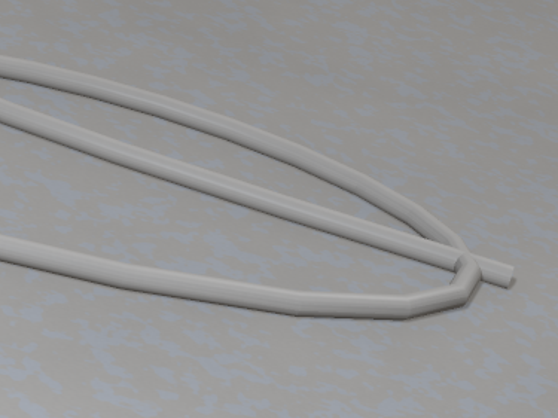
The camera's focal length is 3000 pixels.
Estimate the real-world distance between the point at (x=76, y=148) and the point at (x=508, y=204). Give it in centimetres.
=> 8.5
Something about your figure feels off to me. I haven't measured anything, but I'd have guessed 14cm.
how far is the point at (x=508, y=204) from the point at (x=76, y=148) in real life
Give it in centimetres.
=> 8.5
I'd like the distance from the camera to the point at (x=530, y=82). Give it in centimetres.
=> 62.3
